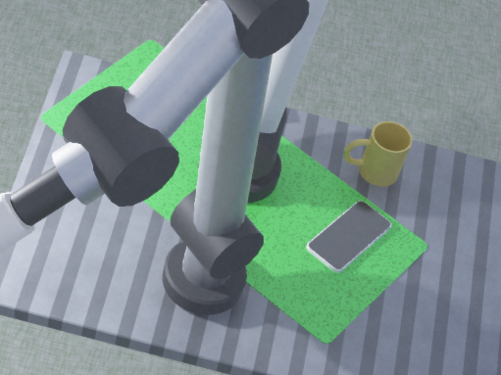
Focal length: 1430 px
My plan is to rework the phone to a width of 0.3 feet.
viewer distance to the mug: 7.4 feet
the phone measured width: 0.2 feet
